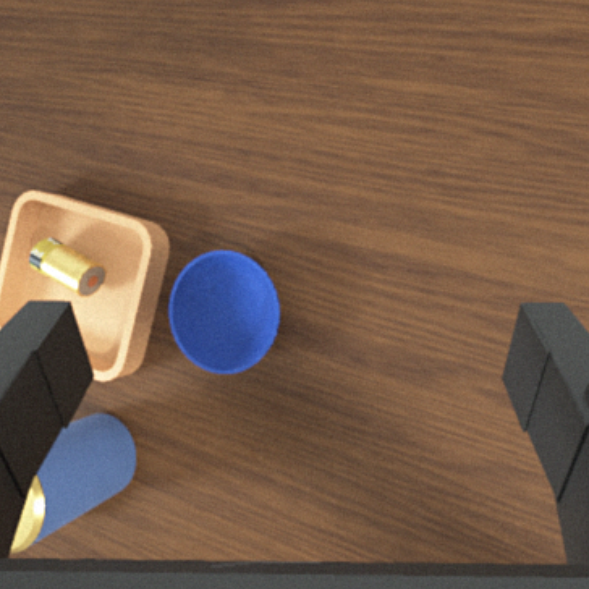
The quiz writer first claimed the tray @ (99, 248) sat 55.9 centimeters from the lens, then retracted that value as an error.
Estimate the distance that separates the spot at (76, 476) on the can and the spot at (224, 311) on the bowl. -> 16.8 centimeters
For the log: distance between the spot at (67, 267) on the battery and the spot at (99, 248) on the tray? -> 3.8 centimeters
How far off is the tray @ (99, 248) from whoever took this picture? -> 49.3 centimeters
